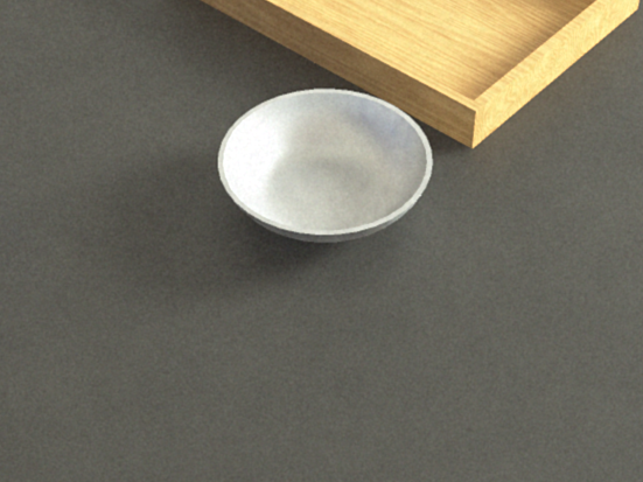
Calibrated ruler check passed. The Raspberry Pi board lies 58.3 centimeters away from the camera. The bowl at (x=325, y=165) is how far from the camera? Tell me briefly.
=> Depth: 80.4 centimeters.
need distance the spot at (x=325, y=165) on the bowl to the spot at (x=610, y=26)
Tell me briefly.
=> 22.4 centimeters
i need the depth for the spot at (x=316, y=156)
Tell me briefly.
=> That's 80.8 centimeters.
